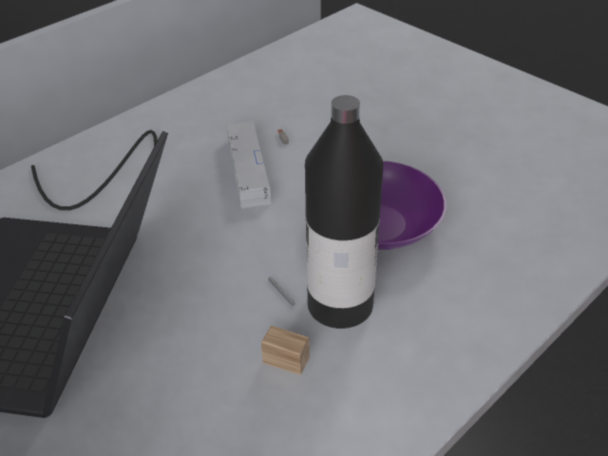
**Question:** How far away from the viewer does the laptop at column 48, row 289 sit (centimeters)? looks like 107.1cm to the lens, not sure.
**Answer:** 97cm

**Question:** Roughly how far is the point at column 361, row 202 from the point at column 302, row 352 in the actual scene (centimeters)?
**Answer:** 19.8cm

